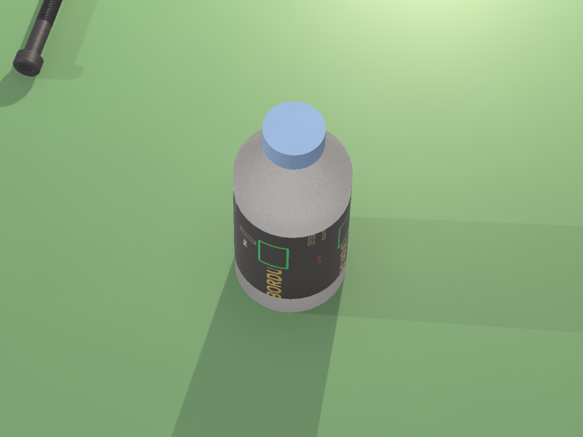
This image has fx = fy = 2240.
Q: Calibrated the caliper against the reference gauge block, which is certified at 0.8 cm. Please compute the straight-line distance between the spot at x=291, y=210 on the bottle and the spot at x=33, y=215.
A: about 17.6 cm
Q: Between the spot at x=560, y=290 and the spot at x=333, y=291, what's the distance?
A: about 11.8 cm
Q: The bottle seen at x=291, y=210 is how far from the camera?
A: about 107.1 cm
